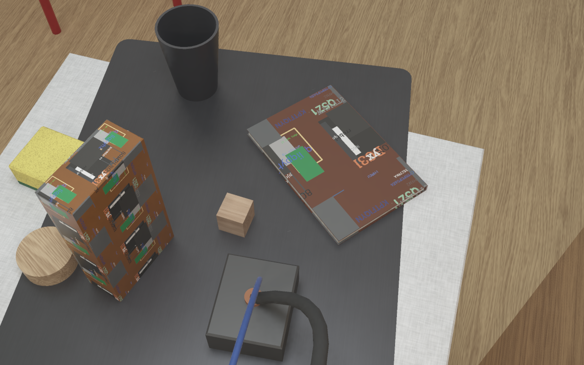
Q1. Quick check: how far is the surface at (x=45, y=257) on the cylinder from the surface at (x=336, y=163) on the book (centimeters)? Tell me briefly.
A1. Looks like 33 centimeters.

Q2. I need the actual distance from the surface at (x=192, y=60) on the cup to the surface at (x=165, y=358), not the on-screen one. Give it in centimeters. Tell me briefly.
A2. About 32.9 centimeters, straight-line.

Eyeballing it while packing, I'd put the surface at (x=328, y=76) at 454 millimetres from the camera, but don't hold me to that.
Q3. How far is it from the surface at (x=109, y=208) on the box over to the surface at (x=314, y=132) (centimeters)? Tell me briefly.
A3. approx 29.1 centimeters

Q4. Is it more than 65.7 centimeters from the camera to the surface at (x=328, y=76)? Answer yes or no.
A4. yes

